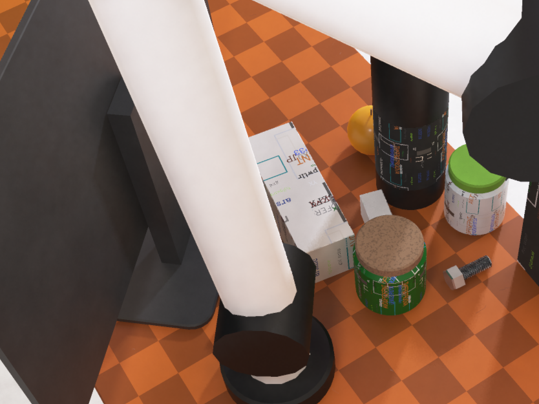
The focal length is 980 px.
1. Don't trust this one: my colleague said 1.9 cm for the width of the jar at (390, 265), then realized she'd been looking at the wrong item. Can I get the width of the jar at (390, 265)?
8 cm
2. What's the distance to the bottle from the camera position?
111.6 cm
